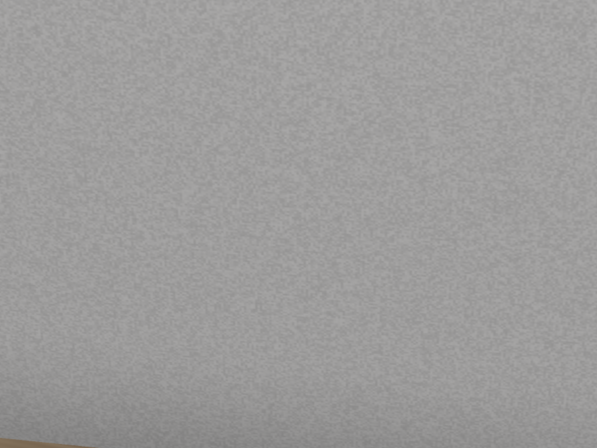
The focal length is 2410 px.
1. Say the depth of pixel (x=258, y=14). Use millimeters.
493 millimeters
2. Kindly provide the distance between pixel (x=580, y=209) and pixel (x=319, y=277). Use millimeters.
63 millimeters
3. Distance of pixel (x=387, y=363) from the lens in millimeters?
559 millimeters
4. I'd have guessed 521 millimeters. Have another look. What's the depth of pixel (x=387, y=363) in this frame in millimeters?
559 millimeters
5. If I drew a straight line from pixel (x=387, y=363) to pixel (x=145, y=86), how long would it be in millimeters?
95 millimeters
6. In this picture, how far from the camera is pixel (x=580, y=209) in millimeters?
518 millimeters
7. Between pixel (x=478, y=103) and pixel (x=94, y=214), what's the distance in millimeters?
94 millimeters
